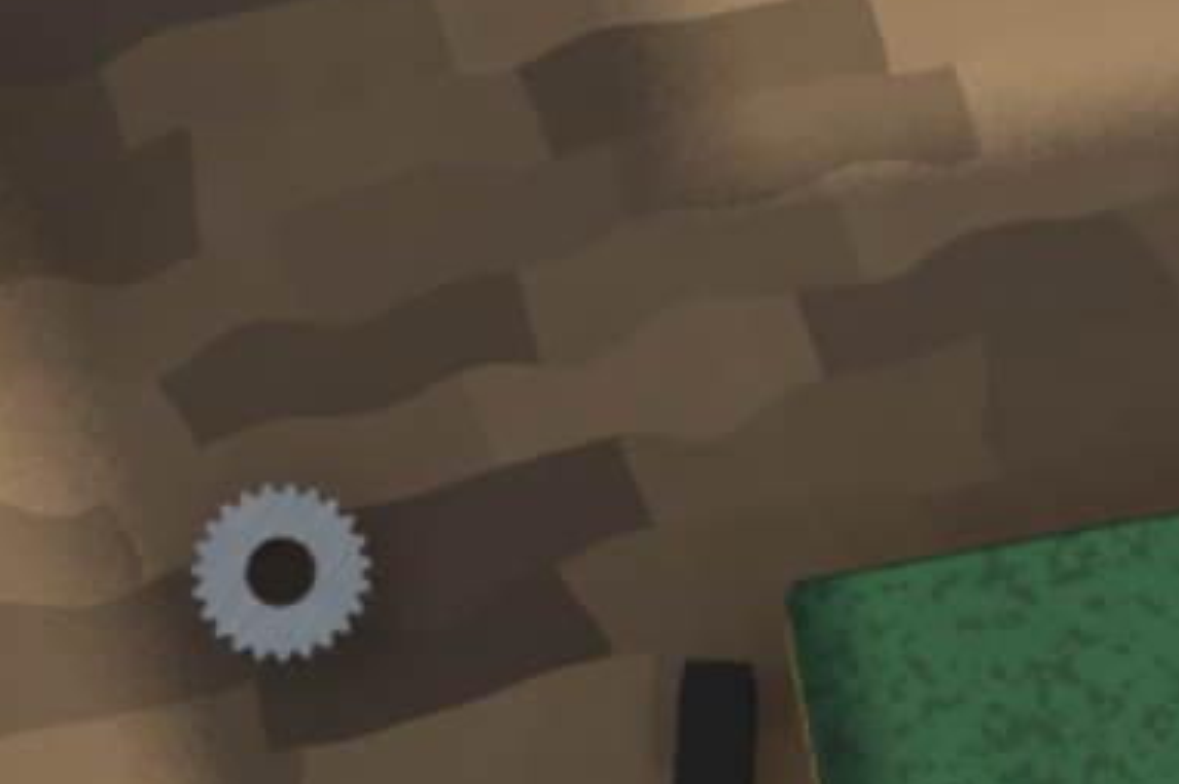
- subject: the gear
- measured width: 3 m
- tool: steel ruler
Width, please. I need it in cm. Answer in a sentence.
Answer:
It looks closer to 3 cm, so I'd double-check that 3 m.
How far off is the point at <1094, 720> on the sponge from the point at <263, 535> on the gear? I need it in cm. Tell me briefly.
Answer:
Roughly 14.7 cm in a straight line.
